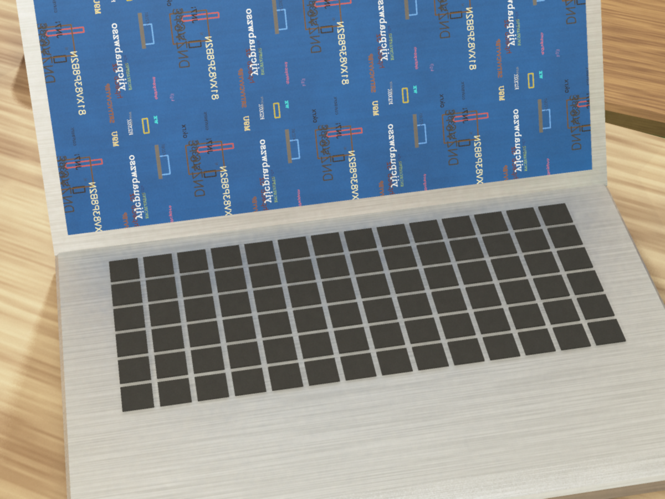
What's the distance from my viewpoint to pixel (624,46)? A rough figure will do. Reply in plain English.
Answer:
Pixel (624,46) is at a depth of 159 centimeters.
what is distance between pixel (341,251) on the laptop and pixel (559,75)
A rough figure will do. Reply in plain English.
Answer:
The direct distance between pixel (341,251) on the laptop and pixel (559,75) works out to 16 centimeters.
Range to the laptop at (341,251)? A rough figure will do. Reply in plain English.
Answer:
Measured from the camera, the laptop at (341,251) is 82 centimeters away.
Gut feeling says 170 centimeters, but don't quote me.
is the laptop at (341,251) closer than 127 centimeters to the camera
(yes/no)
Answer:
Yes
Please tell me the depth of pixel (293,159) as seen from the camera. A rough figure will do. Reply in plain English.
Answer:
Pixel (293,159) sits 82 centimeters from the camera.
